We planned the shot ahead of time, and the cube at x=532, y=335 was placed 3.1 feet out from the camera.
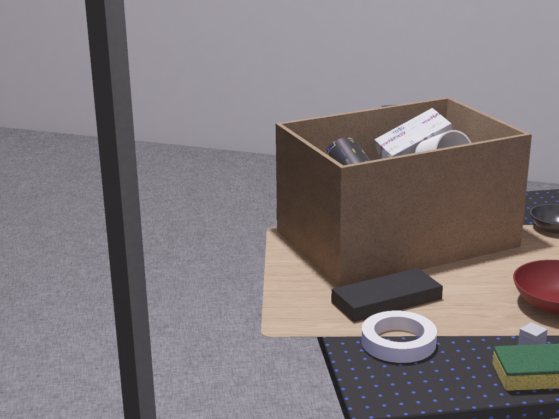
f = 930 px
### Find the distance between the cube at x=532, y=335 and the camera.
3.1 feet

